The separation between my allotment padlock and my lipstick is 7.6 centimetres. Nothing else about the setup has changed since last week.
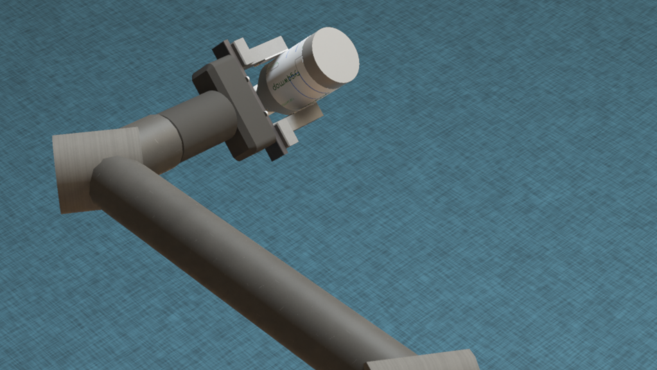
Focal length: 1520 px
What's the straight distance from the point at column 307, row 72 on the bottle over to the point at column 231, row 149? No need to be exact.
10 centimetres.

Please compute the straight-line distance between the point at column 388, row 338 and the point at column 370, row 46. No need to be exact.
214 centimetres.

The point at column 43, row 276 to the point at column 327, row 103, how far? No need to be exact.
69 centimetres.

